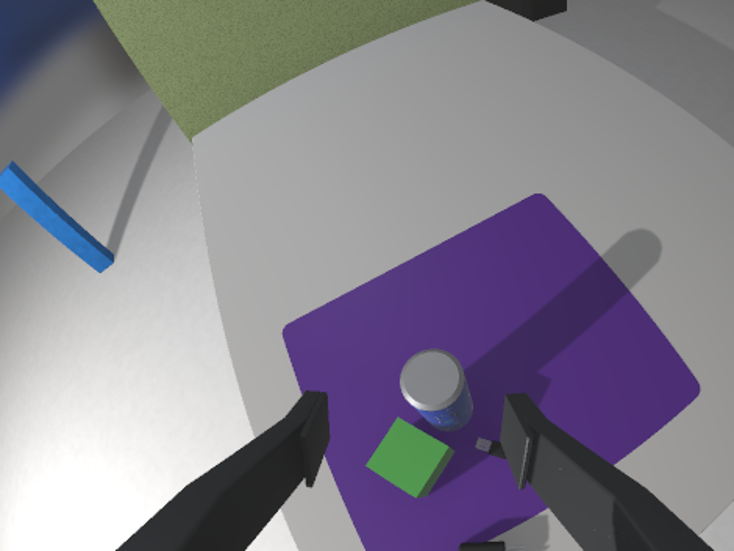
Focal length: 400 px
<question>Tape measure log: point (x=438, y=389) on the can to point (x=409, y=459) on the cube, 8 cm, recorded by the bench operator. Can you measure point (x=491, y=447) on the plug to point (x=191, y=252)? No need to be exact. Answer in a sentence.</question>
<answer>Taking depth into account, point (x=491, y=447) on the plug and point (x=191, y=252) are 161 cm apart.</answer>
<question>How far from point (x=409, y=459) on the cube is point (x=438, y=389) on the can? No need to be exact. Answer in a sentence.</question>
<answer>The direct distance between point (x=438, y=389) on the can and point (x=409, y=459) on the cube works out to 8 cm.</answer>
